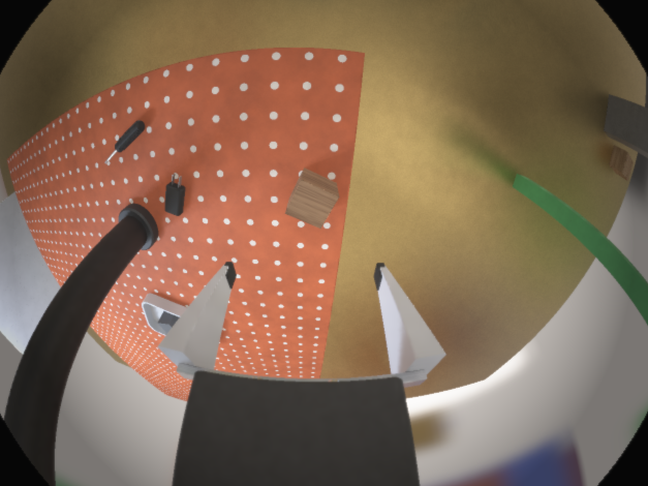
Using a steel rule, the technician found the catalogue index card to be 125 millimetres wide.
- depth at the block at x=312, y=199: 257 millimetres
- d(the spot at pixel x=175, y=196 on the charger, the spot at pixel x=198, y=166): 58 millimetres
